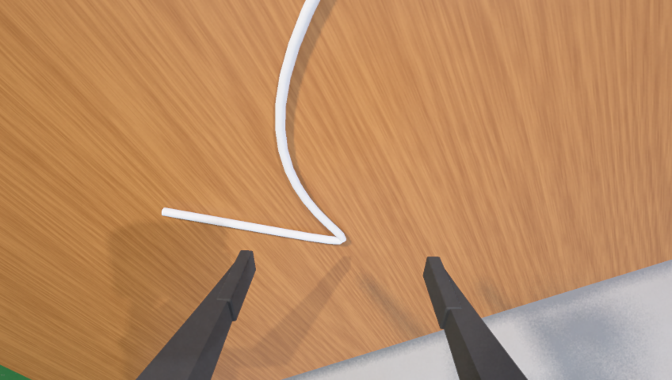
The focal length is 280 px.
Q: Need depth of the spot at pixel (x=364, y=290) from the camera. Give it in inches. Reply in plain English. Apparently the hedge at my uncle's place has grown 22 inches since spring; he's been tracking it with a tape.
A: Measured from the camera, the spot at pixel (x=364, y=290) is 8 inches away.
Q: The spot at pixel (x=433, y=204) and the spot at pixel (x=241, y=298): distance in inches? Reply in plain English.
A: Straight-line distance, the spot at pixel (x=433, y=204) to the spot at pixel (x=241, y=298): 4.6 inches.
